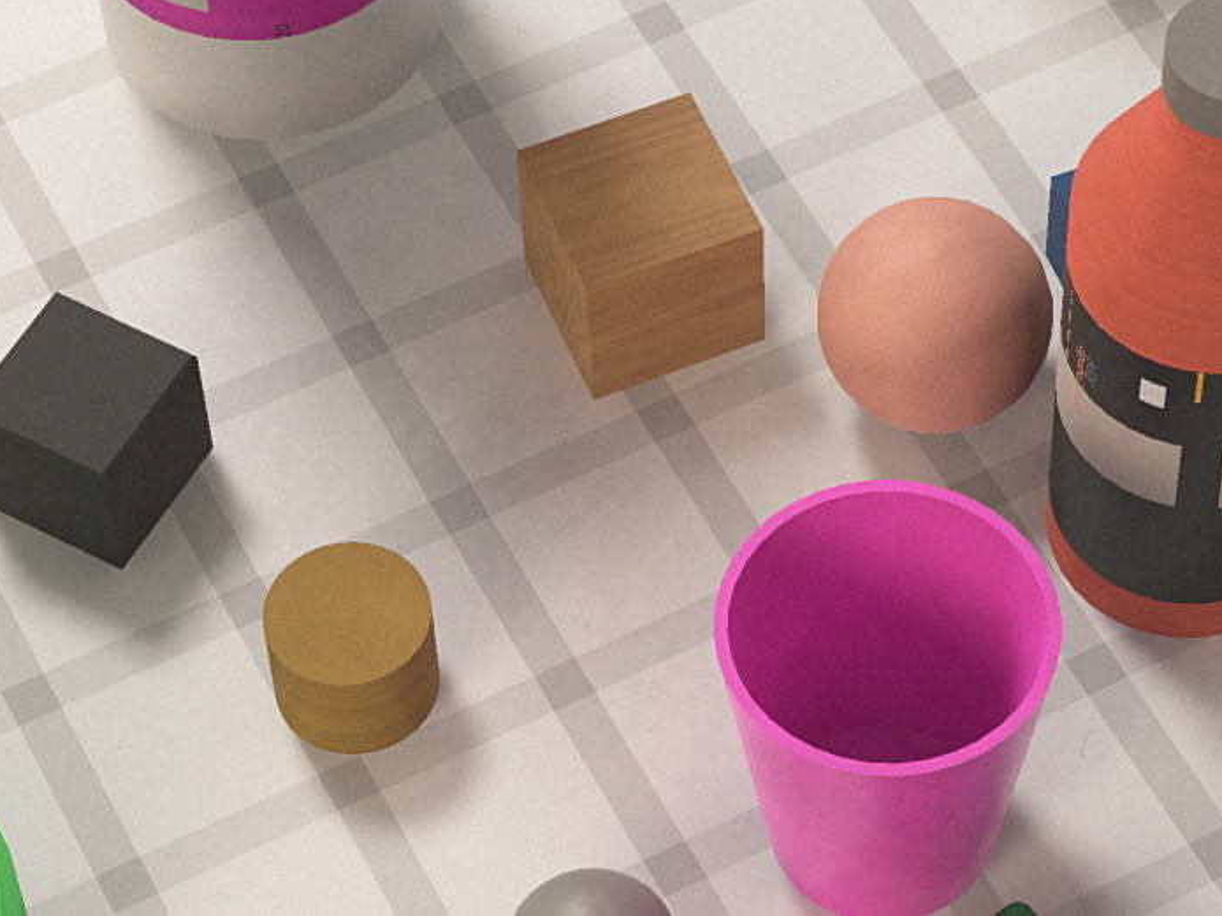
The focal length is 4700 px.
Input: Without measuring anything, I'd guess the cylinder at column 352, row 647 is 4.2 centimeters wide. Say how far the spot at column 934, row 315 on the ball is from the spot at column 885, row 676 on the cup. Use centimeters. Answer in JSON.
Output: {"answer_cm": 8.6}
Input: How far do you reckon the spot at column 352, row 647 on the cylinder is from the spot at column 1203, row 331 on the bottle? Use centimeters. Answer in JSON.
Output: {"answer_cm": 21.1}
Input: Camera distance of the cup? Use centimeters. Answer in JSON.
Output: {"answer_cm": 107.3}
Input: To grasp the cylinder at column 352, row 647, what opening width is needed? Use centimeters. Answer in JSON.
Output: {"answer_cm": 3.8}
